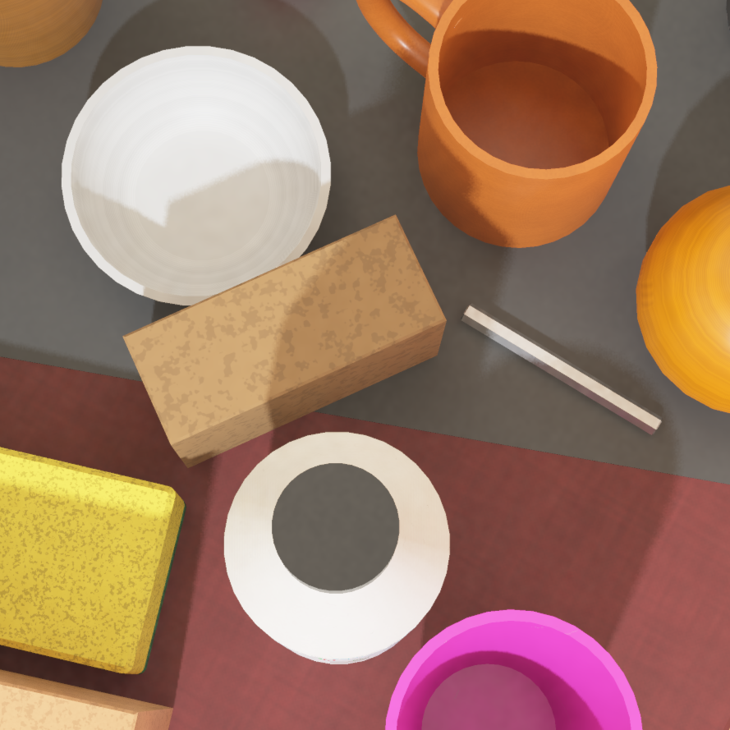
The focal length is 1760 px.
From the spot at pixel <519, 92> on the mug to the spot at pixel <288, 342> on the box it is 134 mm.
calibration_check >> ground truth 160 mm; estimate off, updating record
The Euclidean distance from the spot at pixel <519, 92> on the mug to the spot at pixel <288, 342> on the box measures 160 mm.
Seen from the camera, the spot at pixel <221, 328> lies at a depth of 628 mm.
